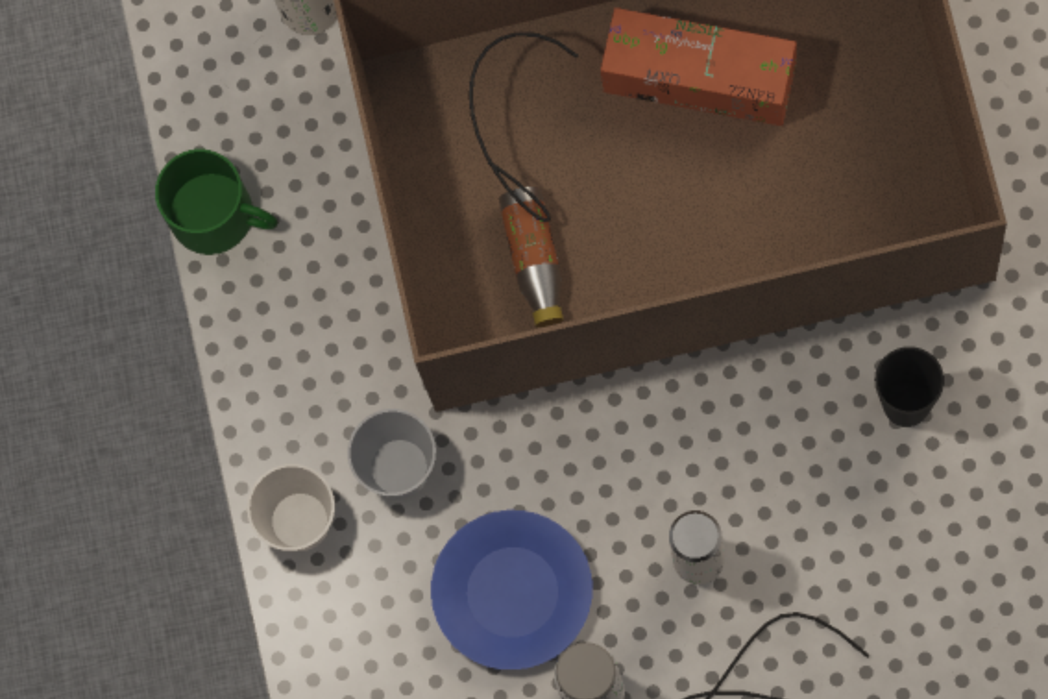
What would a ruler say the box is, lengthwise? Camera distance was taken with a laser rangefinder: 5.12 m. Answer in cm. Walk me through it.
Distance ≈ 512.0 cm, as given
Endpoints: (604, 49), (789, 84)
Span in pixels = √((789 - 604)² + (84 - 49)²) = 188 px
Focal length ≈ 3790 px
Actual span = distance × span in pixels / focal length = 512.0 × 188 / 3790 = 25.4 cm
